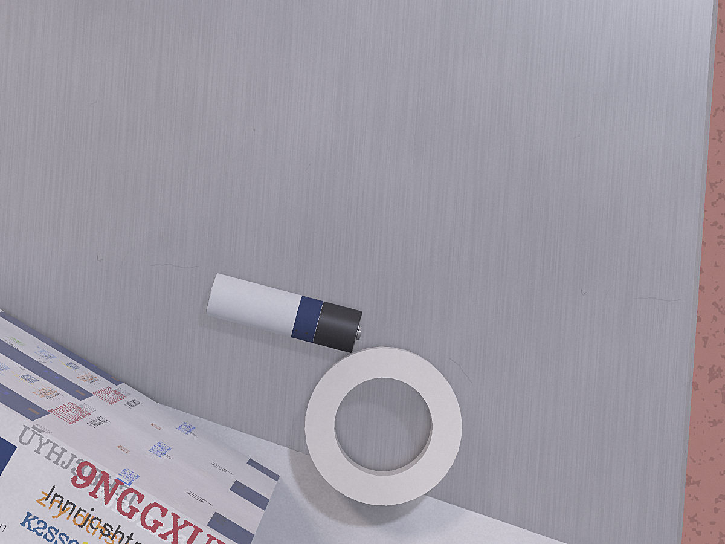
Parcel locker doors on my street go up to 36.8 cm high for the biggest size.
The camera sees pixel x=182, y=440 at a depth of 70.1 cm.
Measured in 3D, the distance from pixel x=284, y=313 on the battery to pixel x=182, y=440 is 7.3 cm.
